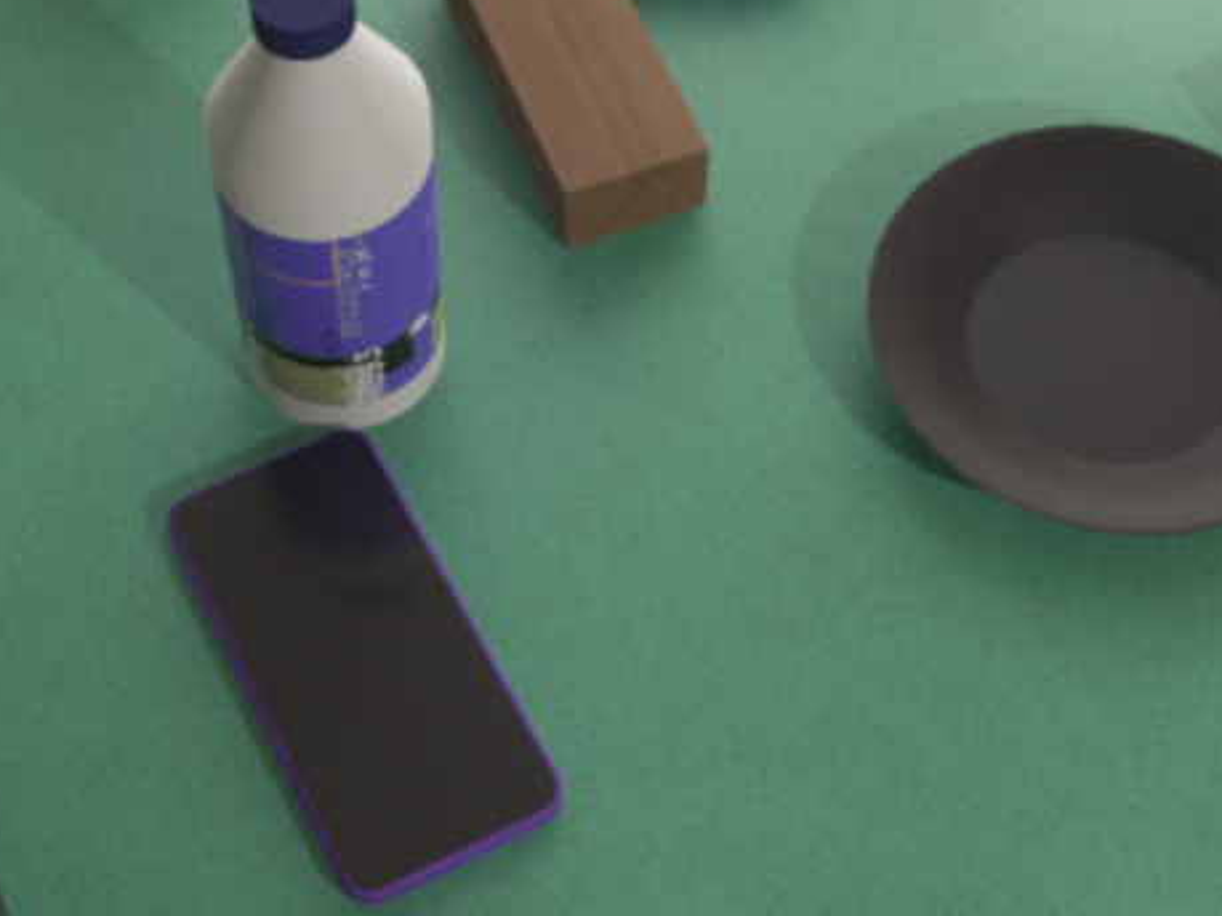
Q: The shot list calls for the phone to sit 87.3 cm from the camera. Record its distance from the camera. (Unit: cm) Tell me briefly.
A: Maybe 77.2 cm.
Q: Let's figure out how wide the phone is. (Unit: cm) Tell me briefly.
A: 7.3 cm
